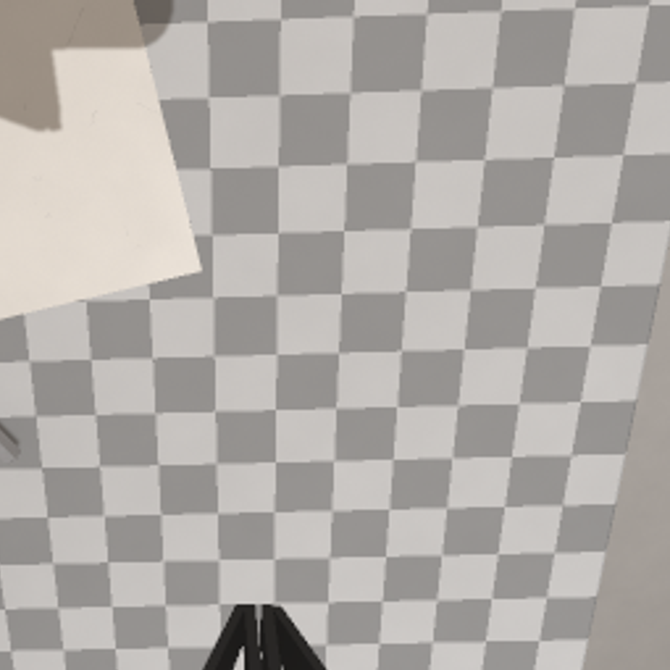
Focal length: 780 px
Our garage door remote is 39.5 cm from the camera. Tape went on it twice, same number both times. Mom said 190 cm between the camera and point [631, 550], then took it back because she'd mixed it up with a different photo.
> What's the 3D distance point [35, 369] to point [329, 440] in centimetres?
11.6 cm
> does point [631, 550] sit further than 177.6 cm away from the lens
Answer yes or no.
no
